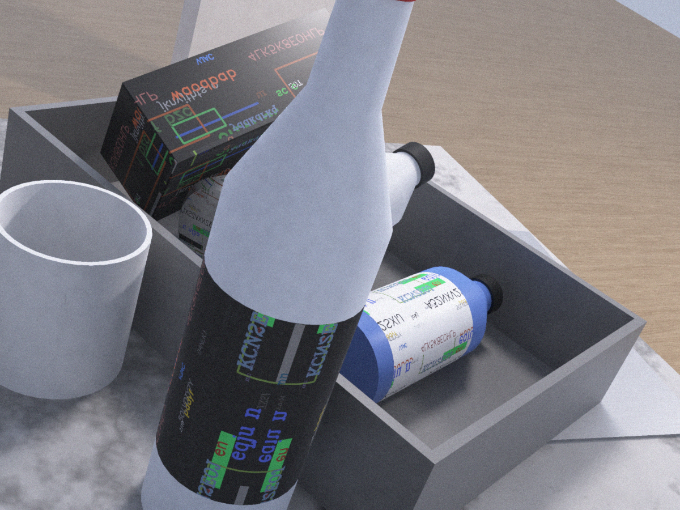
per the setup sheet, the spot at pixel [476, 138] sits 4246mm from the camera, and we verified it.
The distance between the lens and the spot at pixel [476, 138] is 4246mm.
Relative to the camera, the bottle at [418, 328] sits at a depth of 749mm.
